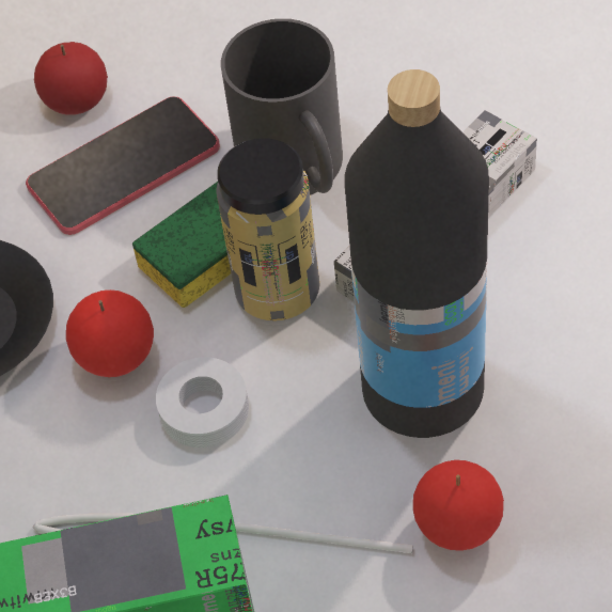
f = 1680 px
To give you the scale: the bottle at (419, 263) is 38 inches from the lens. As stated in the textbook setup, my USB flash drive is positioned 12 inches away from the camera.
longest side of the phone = 6 inches
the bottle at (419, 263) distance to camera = 38 inches
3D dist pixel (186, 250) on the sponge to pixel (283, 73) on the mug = 6 inches
